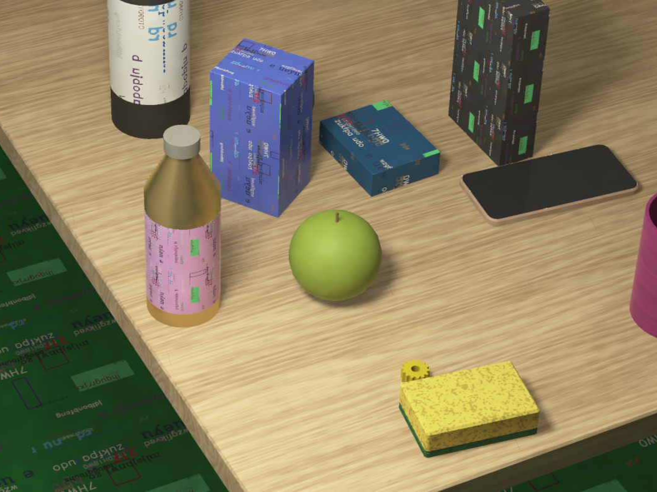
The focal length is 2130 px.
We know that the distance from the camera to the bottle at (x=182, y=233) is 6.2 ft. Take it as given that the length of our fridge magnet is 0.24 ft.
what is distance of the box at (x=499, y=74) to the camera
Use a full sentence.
The z-distance from the camera to the box at (x=499, y=74) is 6.9 ft.
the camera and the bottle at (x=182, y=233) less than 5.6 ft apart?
No
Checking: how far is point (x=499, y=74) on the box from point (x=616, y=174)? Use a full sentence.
The 3D distance between point (x=499, y=74) on the box and point (x=616, y=174) comes to 0.5 ft.
